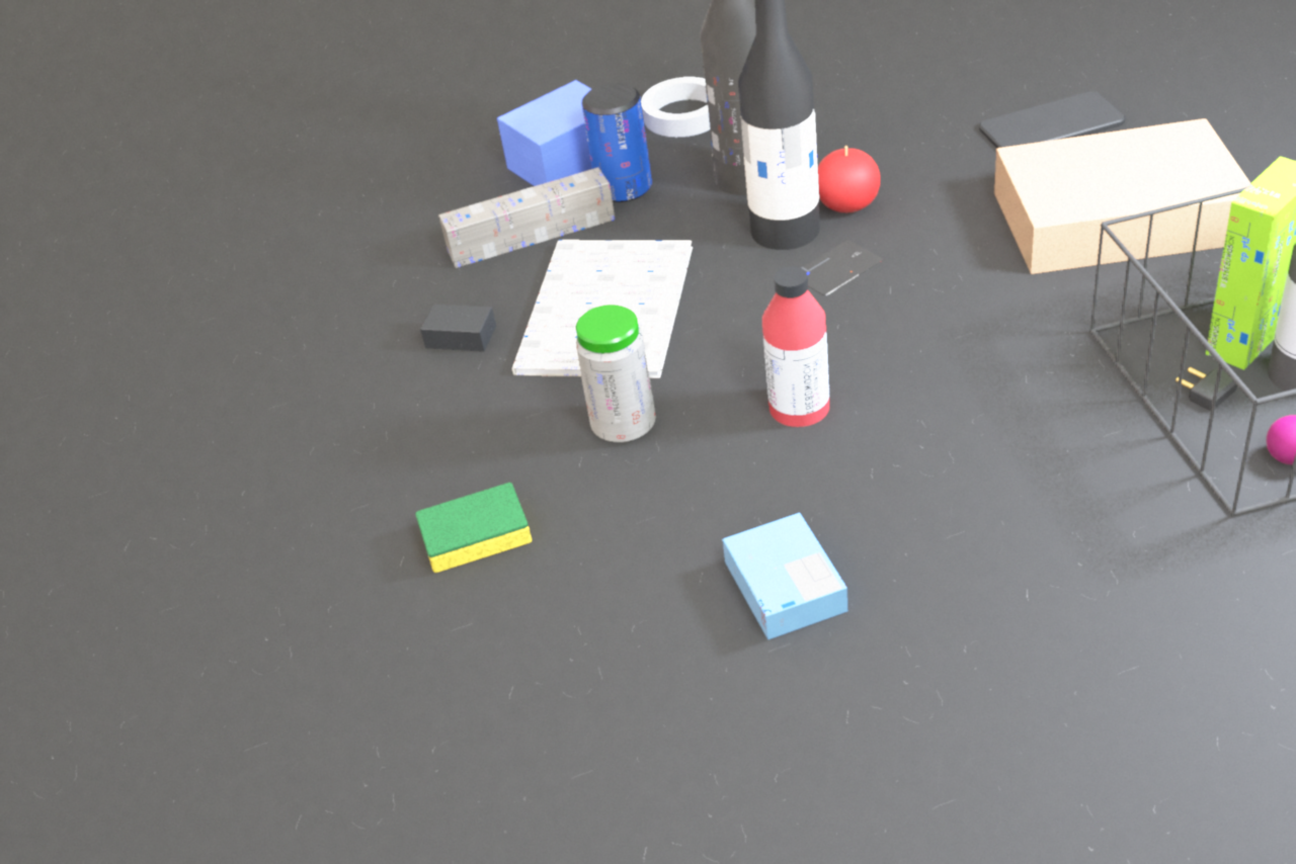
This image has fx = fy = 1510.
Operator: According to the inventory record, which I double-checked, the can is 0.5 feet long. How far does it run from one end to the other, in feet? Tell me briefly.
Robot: According to the information above, 0.5 feet.
